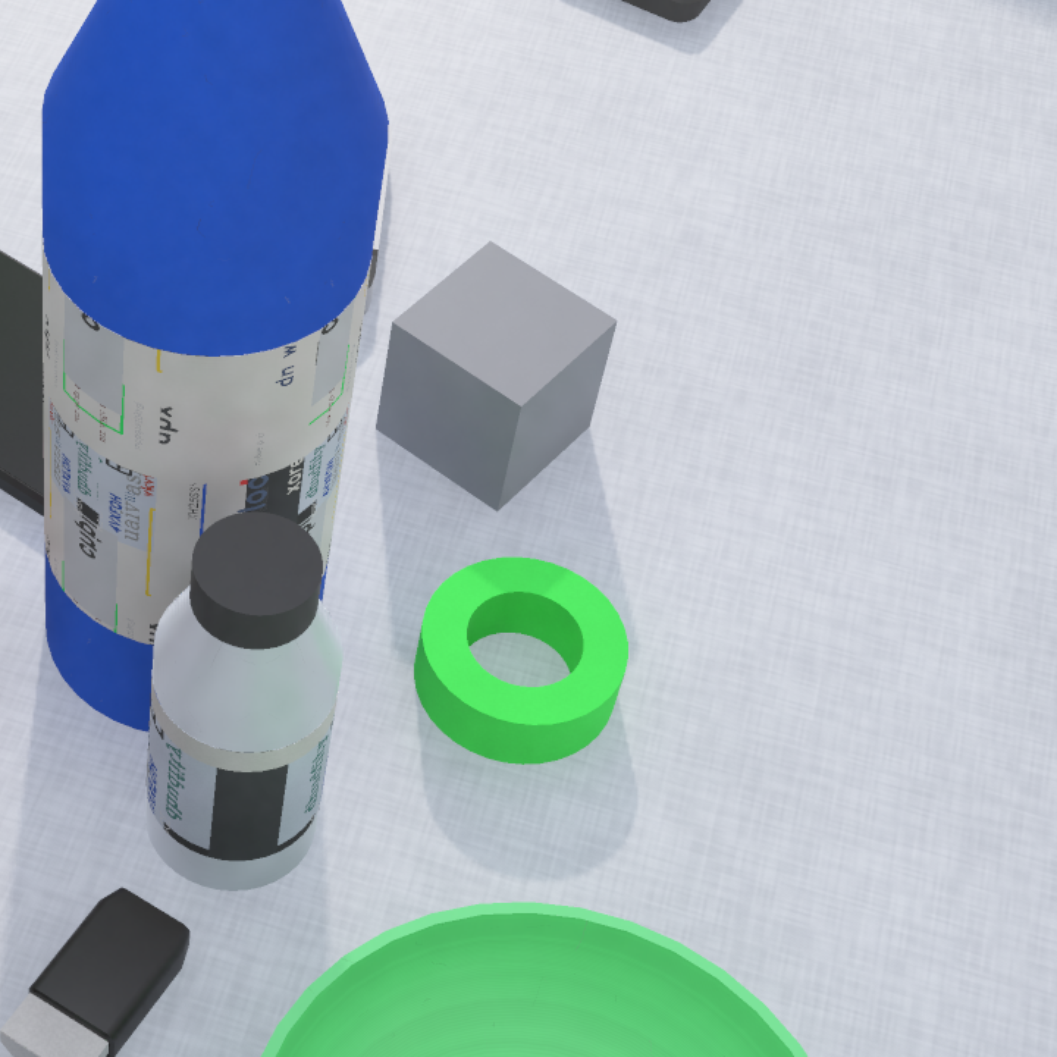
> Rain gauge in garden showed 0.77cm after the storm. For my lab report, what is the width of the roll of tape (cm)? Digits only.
5.5
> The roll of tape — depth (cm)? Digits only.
62.9
